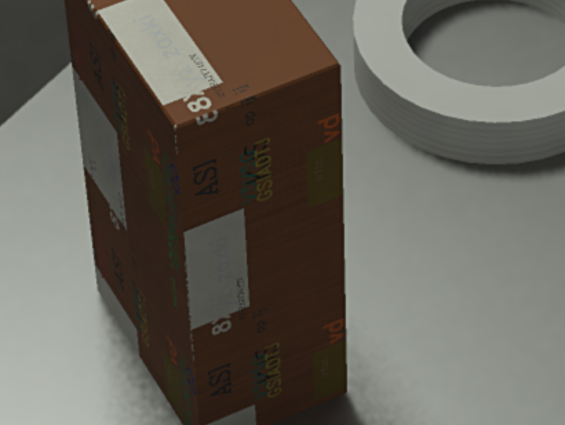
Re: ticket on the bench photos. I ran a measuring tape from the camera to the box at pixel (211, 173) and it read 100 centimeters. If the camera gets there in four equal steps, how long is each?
Going by the figure you gave, it's 25 centimeters.
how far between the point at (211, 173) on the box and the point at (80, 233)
In the real scene, the point at (211, 173) on the box and the point at (80, 233) are separated by 19.4 centimeters, point to point.
